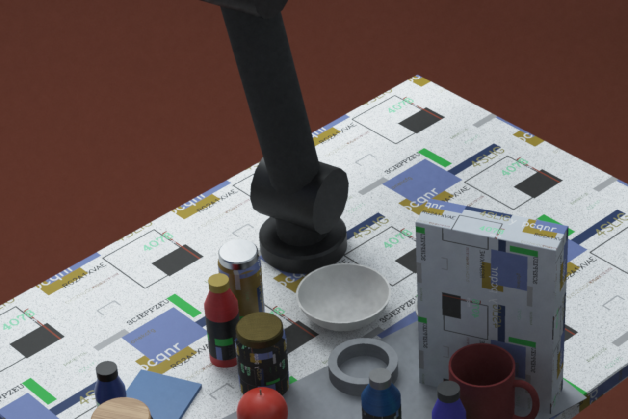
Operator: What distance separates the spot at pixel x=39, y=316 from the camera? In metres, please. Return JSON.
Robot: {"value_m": 2.83}
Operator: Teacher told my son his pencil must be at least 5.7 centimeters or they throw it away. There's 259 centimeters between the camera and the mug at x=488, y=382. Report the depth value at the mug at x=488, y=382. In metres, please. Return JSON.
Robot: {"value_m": 2.59}
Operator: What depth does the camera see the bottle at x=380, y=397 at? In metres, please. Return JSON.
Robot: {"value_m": 2.49}
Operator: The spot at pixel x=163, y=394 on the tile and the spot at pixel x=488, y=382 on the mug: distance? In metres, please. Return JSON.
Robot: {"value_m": 0.47}
